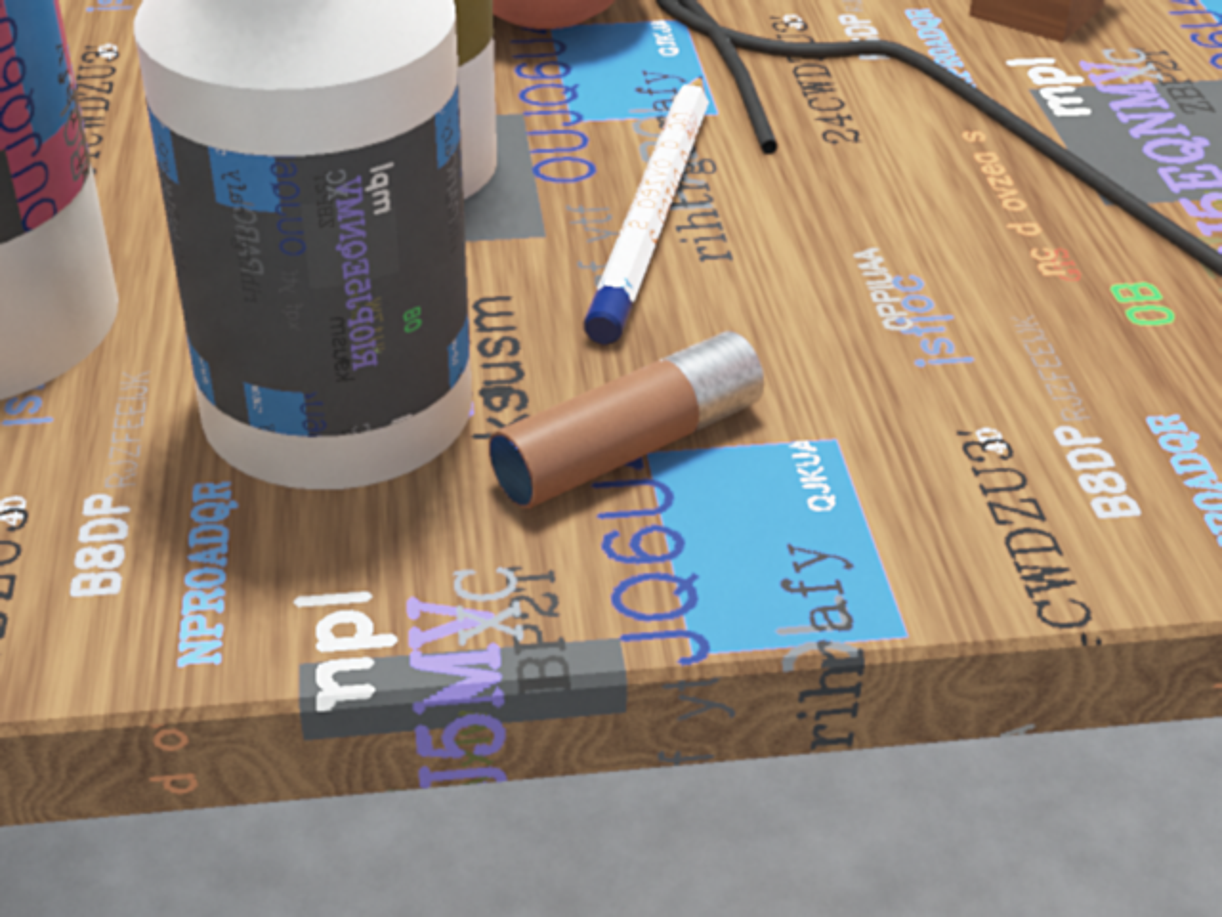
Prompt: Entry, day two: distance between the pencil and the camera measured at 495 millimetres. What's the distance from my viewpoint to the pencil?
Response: 495 millimetres.

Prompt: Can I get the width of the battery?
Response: Approx. 19 millimetres.

